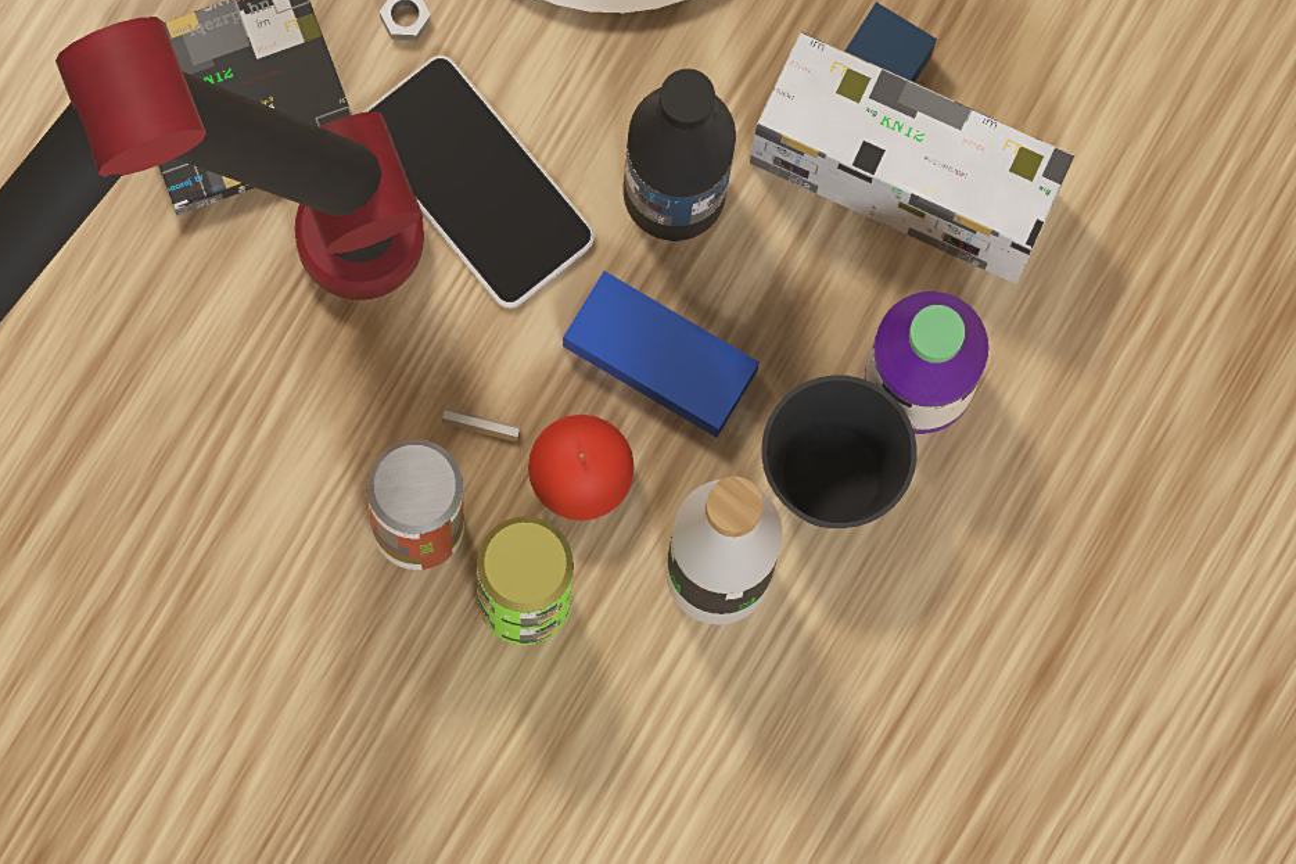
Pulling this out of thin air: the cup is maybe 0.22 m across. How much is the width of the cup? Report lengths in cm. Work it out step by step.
Distance from the camera ≈ 323.3 cm
Edges: (767, 475), (910, 427)
Size in pixels = √((910 - 767)² + (475 - 427)²) = 151 px
Focal length ≈ 5730 px
Real size = distance from the camera × size in pixels / focal length = 323.3 × 151 / 5730 = 8.5 cm
